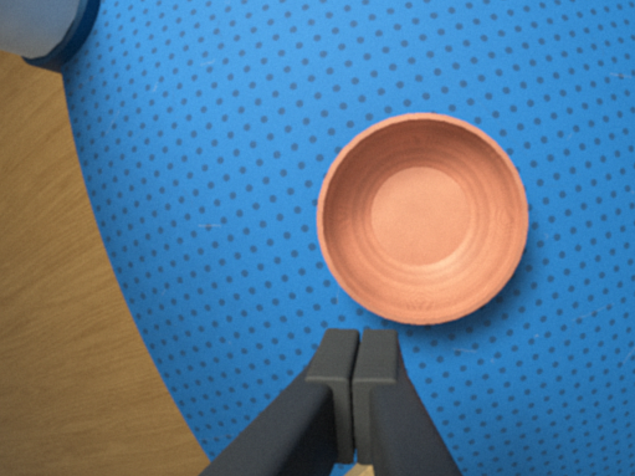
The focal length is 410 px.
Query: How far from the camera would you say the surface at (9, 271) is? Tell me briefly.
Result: Maybe 1445 mm.
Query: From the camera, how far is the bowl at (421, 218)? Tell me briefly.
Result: Its depth is about 232 mm.
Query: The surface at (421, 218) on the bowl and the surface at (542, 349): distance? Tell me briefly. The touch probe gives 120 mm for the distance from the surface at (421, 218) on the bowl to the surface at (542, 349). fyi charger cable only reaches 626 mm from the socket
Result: 120 mm
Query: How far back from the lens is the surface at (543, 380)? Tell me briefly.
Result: That's 230 mm.
